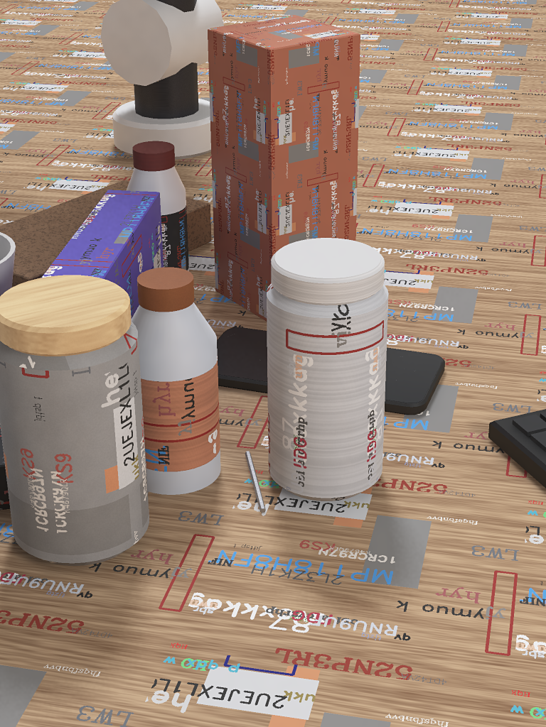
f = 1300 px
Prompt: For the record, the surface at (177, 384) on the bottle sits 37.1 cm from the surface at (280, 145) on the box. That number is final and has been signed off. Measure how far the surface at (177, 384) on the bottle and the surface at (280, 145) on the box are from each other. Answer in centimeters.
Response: 37.1 cm

